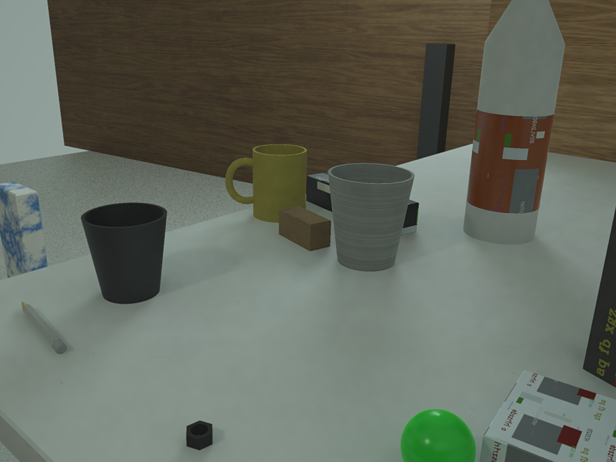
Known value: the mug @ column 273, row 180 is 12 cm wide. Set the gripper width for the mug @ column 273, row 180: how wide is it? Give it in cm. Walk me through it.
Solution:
Actual size = 12.0 cm (as stated)
Answer: 12.0 cm
